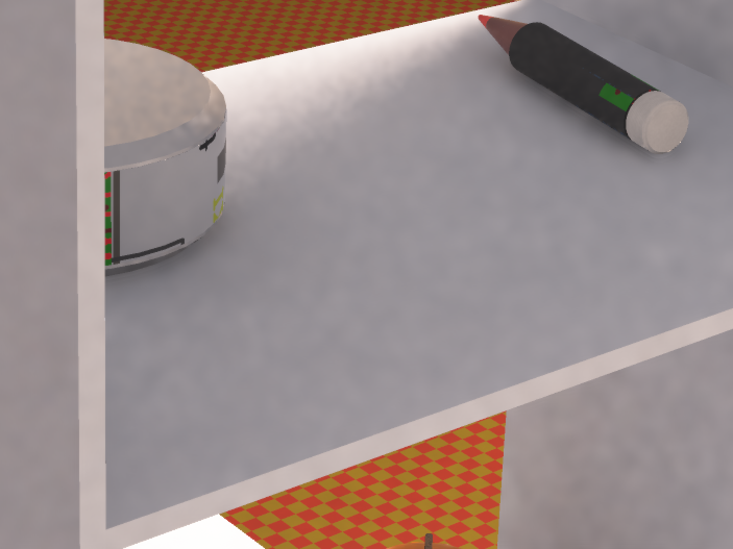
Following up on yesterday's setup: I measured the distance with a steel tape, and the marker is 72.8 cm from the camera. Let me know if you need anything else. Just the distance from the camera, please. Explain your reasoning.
Depth ≈ 72.8 cm (from the question)
So the depth is 72.8 cm.
